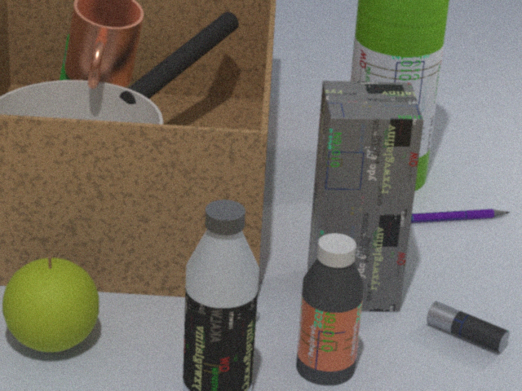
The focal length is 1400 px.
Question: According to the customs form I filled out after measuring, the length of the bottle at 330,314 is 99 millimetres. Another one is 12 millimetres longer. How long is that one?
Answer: 111 millimetres.

